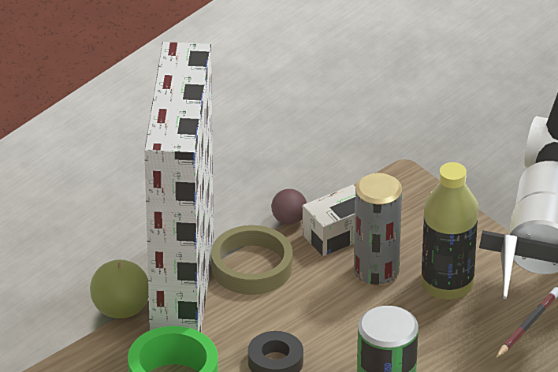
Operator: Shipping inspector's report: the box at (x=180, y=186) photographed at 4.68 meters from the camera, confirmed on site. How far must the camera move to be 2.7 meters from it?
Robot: 1.98 meters.
